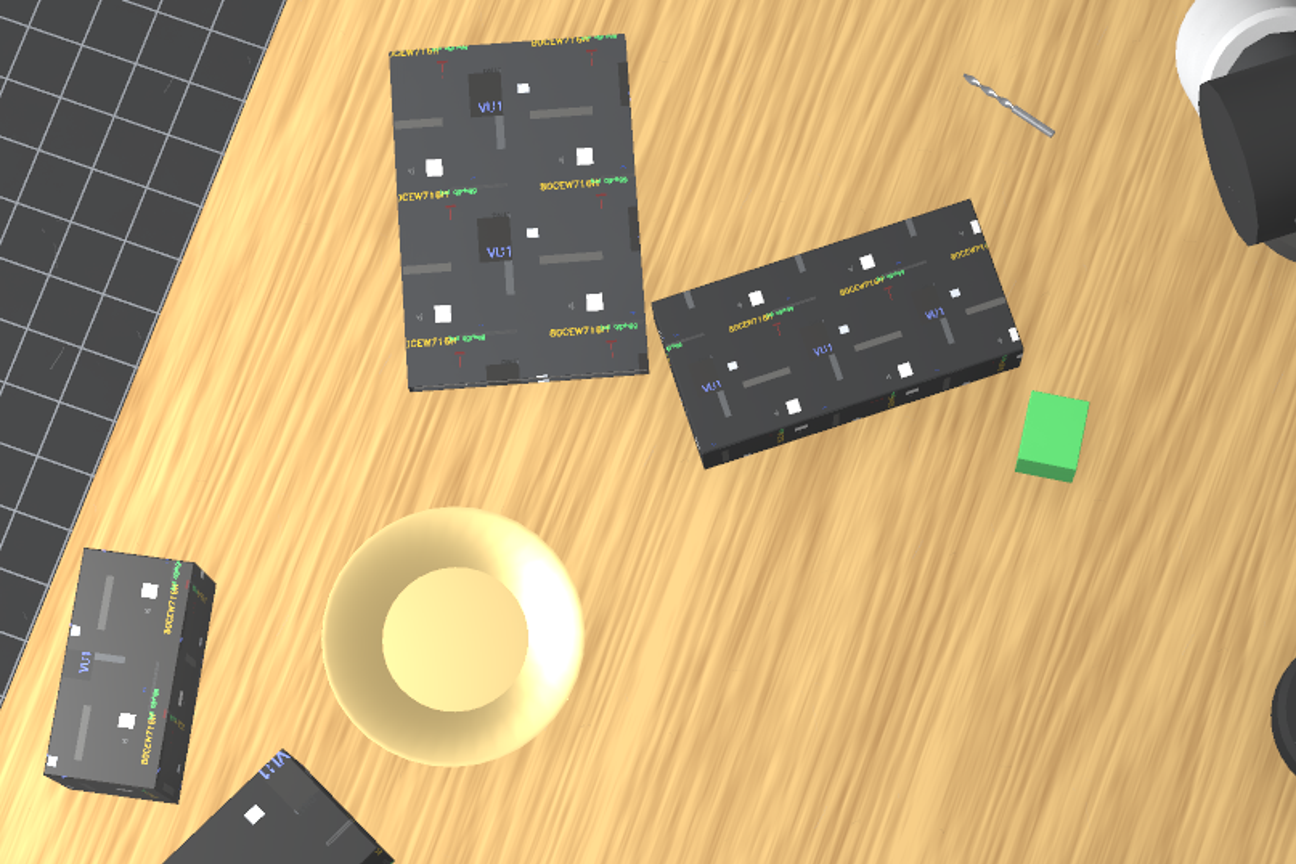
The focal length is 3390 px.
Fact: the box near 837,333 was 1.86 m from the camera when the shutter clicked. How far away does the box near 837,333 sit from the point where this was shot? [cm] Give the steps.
Depth = 186.0 cm (from the question)
There's nothing to calculate: the depth is 186.0 cm.
